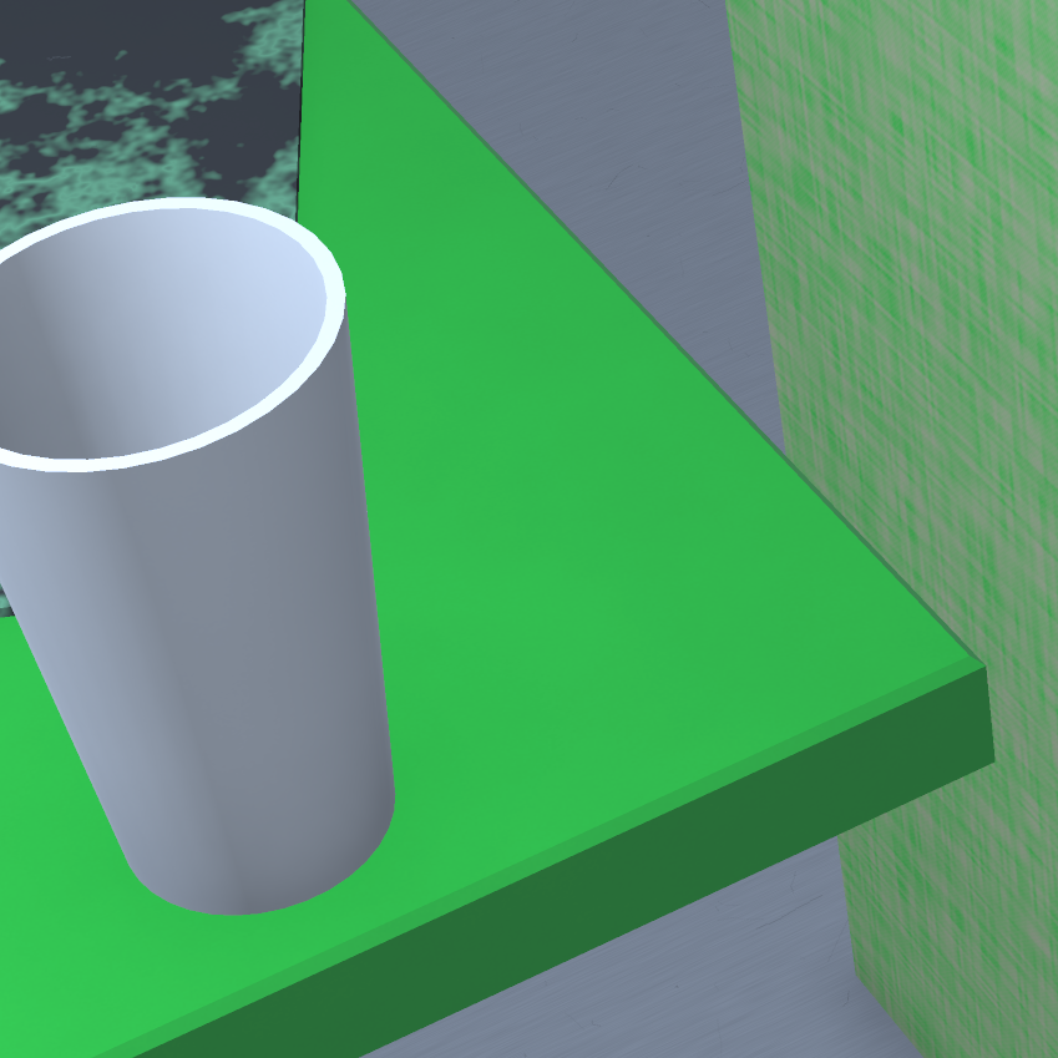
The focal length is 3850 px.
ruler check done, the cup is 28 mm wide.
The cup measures 28 mm across.
